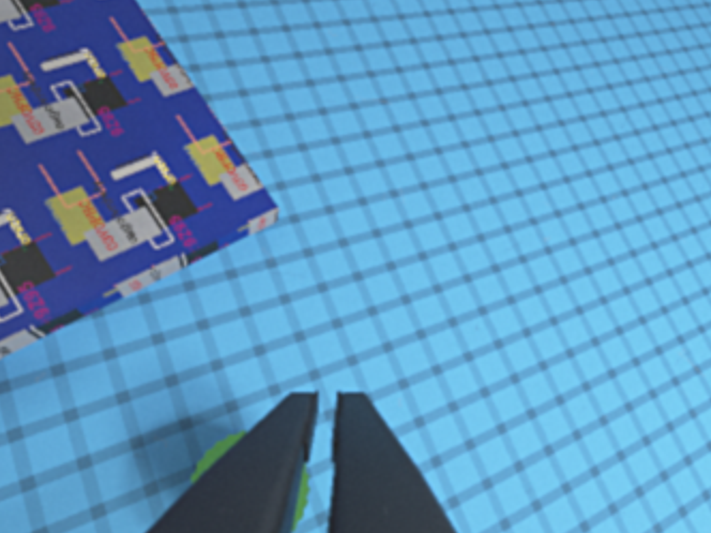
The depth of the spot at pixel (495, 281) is 0.278 metres.
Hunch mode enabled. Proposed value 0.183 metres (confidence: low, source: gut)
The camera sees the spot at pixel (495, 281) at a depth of 0.278 metres.
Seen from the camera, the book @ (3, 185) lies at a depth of 0.217 metres.
